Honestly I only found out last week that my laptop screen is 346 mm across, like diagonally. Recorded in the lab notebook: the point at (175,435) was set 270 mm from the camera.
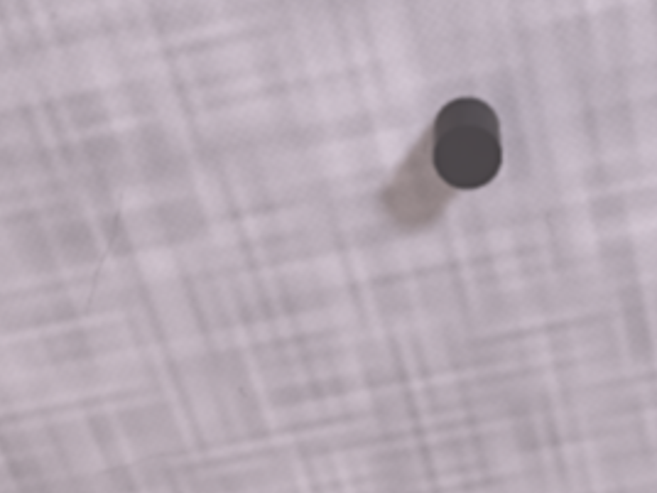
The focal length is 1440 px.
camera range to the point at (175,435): 270 mm.
